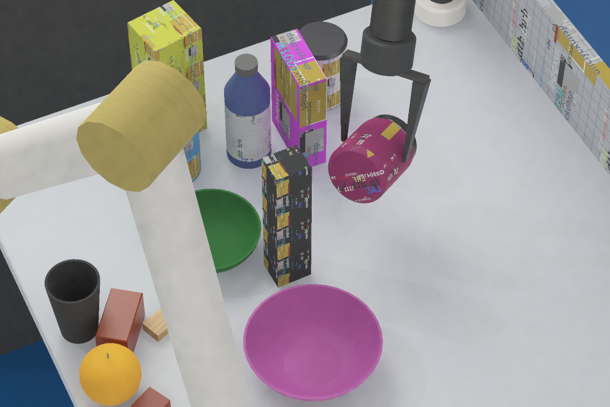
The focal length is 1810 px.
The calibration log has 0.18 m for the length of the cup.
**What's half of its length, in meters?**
0.09 m.

